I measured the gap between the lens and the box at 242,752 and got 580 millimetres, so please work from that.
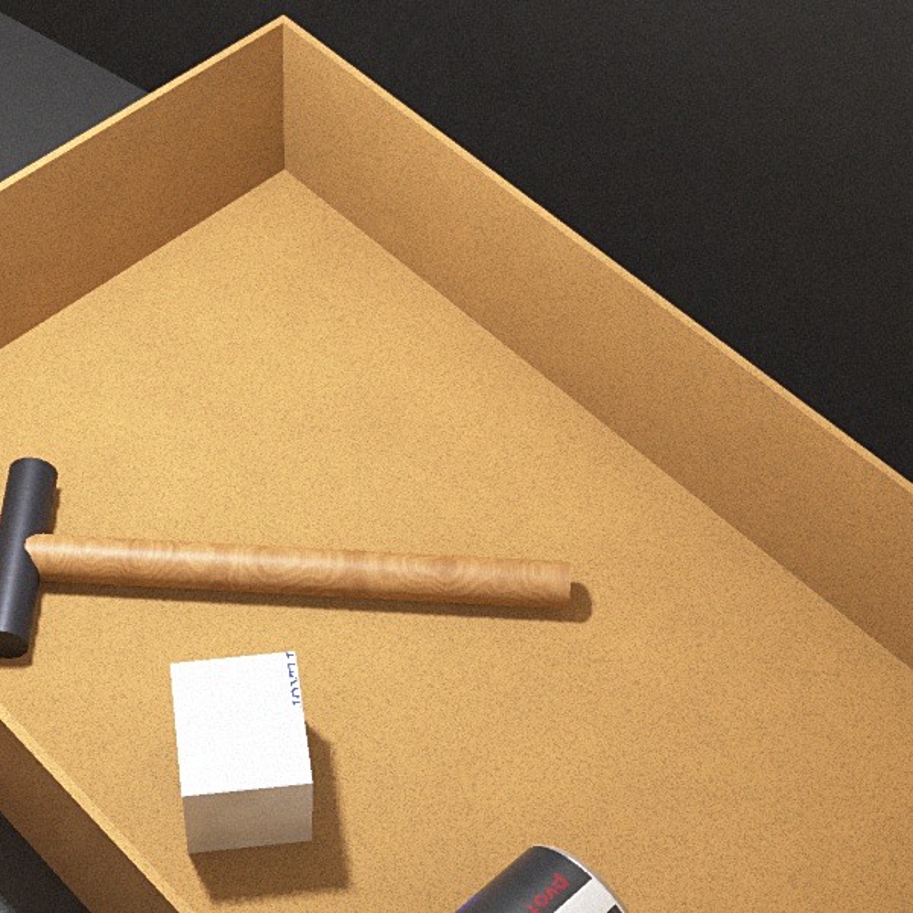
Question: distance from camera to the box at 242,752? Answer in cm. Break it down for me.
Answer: Depth = 58.0 cm (from the question)
No estimate is needed, so the answer is 58.0 cm.
